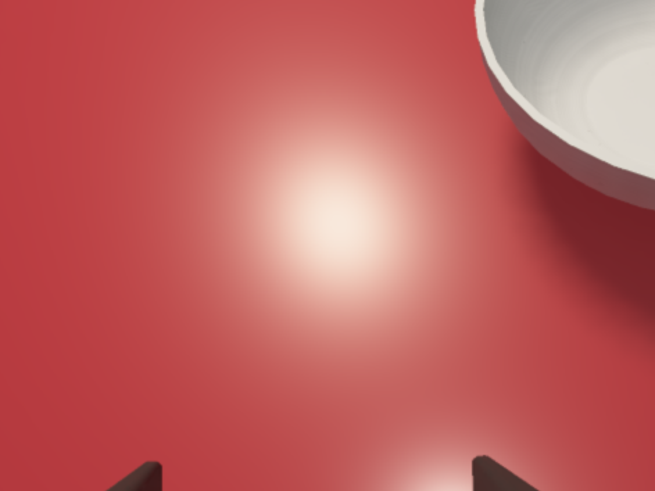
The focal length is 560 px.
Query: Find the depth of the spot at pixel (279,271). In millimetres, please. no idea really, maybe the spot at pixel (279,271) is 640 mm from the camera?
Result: 254 mm.
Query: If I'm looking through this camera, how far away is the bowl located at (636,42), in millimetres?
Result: 259 mm.
